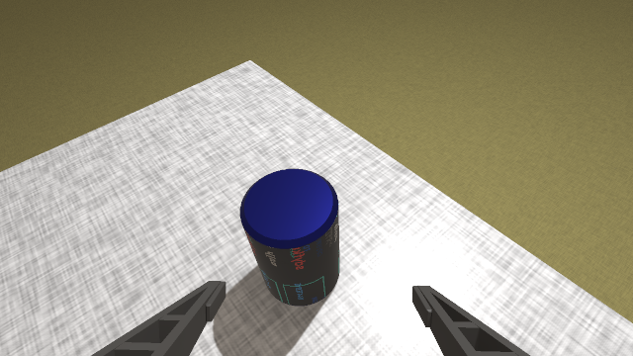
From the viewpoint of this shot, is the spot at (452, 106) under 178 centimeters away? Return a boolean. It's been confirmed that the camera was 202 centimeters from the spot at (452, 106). false
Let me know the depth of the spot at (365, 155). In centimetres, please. 54
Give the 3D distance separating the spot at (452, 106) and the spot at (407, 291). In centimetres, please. 185
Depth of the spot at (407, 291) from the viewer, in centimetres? 39
